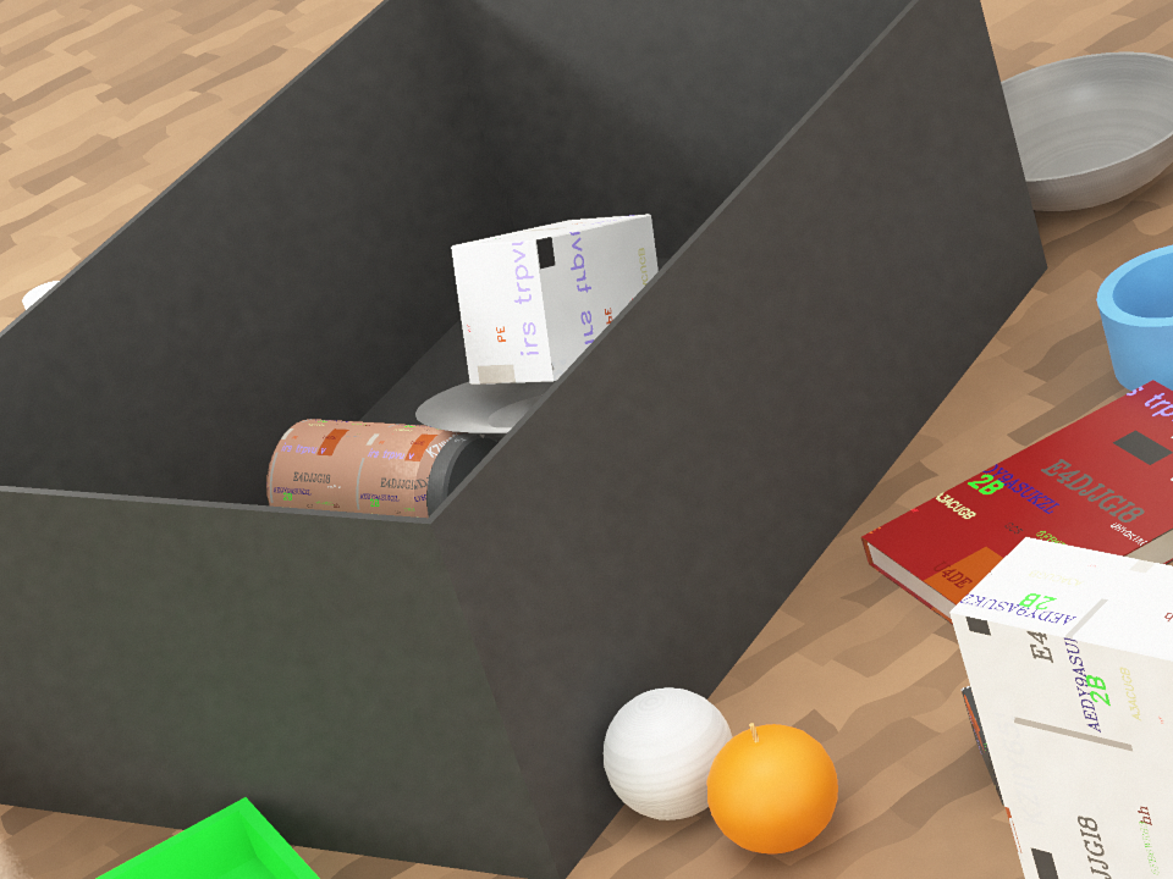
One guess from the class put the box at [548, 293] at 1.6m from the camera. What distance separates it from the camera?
2.1m
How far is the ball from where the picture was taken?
1.77m
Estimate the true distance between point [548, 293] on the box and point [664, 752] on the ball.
0.41m
